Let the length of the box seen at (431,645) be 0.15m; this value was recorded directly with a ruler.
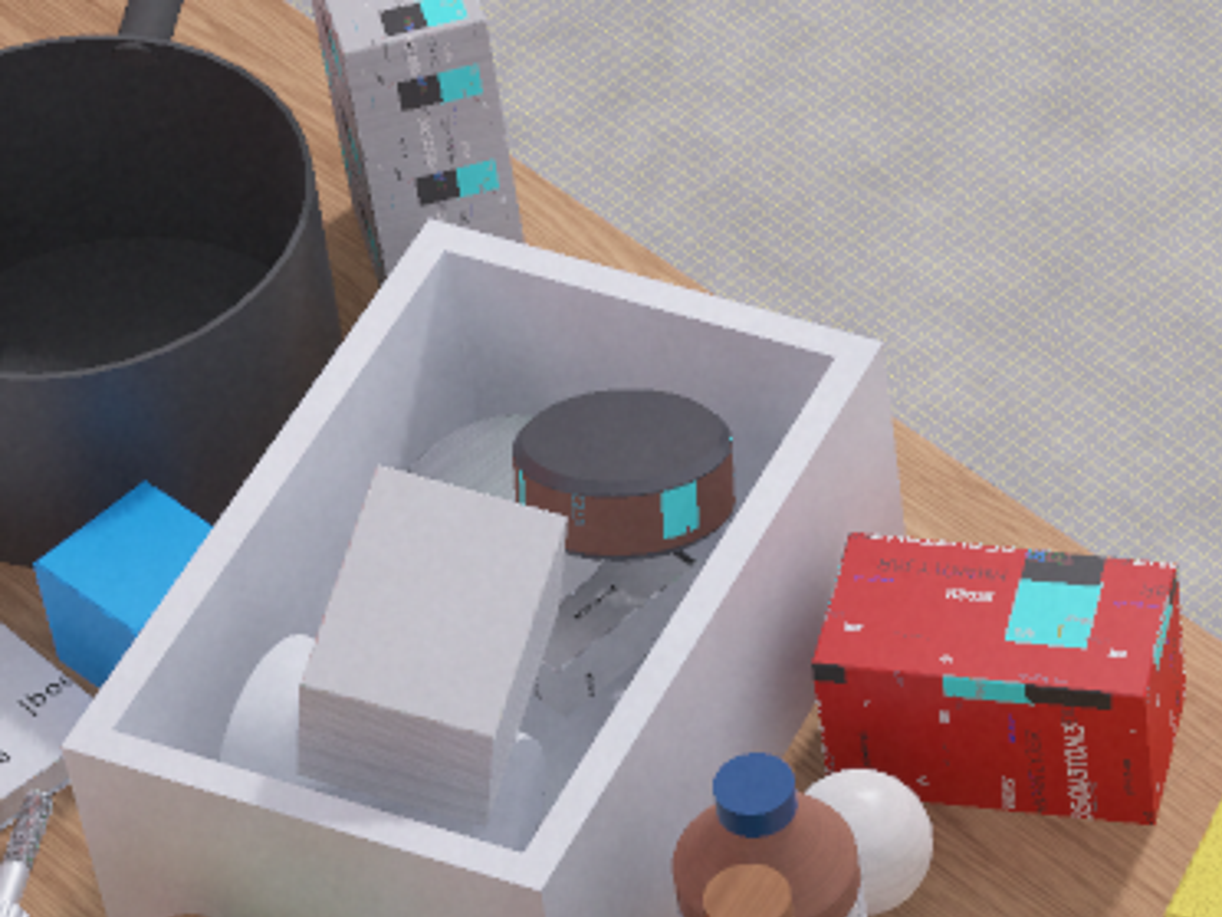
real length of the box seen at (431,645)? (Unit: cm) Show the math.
Real span ≈ 15.0 cm, as given
There's nothing to calculate: the length is 15.0 cm.
